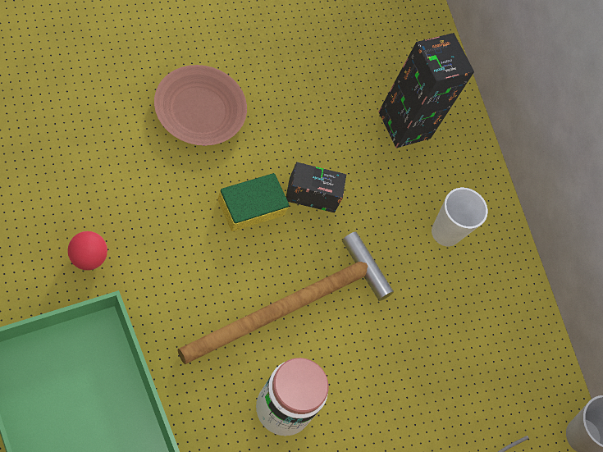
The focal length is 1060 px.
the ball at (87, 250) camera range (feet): 4.9
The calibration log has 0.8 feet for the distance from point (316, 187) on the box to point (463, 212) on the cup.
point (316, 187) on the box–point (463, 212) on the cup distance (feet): 0.8
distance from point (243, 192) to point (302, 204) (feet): 0.3
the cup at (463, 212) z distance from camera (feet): 5.6
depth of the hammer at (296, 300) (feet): 5.2
